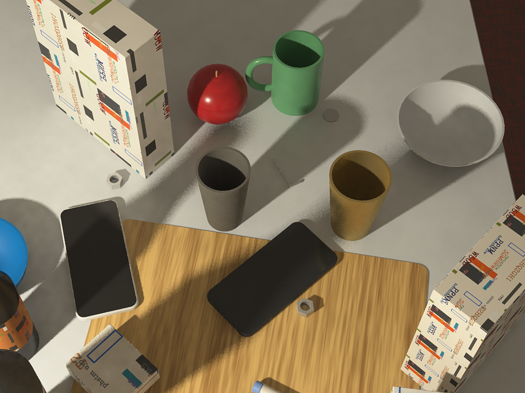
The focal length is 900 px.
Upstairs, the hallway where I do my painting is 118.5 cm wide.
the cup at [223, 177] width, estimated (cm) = 5.9
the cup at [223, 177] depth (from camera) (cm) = 114
